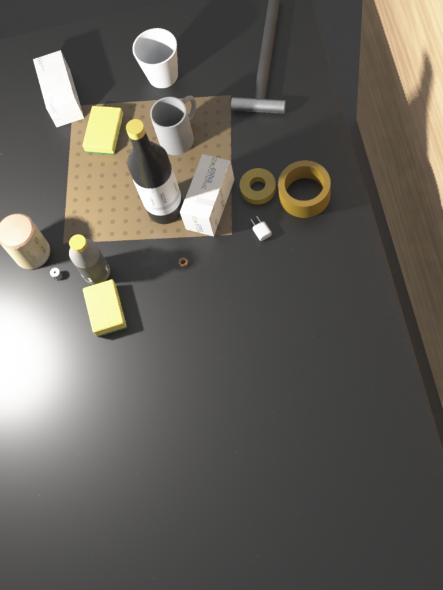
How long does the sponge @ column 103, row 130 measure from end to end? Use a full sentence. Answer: The overall length of the sponge @ column 103, row 130 works out to 10 centimeters.
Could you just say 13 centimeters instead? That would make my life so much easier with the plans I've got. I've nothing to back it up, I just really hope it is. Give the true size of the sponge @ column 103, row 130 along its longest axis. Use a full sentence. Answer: The span of the sponge @ column 103, row 130 along its longest direction is 10 centimeters.
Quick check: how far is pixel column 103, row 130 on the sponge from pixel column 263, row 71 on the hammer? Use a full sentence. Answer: A straight line from pixel column 103, row 130 on the sponge to pixel column 263, row 71 on the hammer would be 36 centimeters long.
